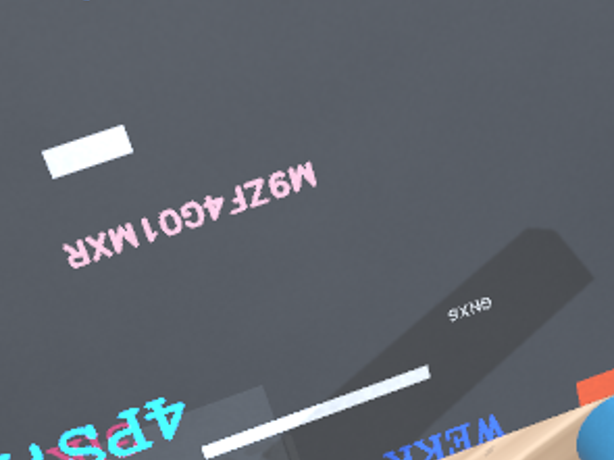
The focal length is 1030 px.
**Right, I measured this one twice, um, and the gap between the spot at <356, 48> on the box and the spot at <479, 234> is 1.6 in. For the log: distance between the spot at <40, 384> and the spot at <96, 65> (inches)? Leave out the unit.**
2.2

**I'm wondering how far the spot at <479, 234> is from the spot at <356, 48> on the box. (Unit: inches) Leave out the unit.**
1.6

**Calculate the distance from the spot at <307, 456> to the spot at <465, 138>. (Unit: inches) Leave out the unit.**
2.5

